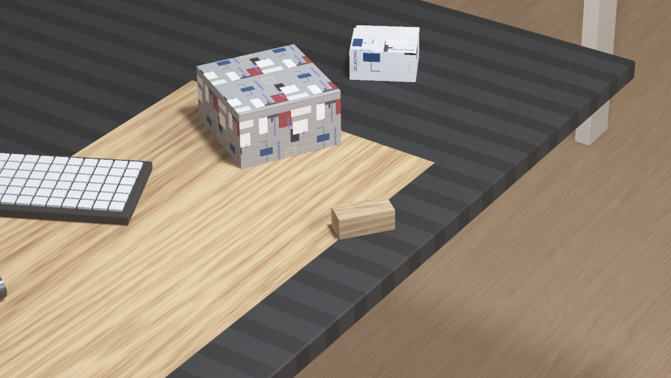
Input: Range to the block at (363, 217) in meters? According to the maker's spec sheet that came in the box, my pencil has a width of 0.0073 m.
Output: 2.15
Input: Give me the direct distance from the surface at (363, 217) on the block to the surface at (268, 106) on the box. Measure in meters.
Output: 0.22
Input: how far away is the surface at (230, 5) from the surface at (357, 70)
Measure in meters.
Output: 0.3
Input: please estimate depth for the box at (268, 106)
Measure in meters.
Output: 2.27
